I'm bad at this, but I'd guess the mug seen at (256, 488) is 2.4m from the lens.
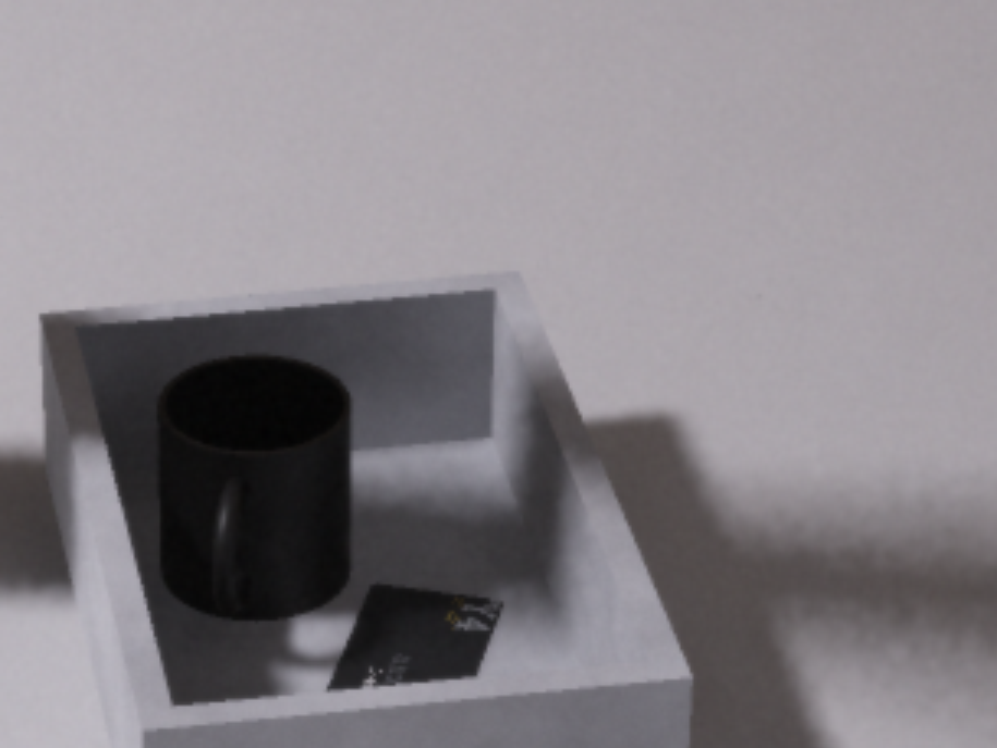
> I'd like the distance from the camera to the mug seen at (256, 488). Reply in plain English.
The depth of the mug seen at (256, 488) is 1.8m.
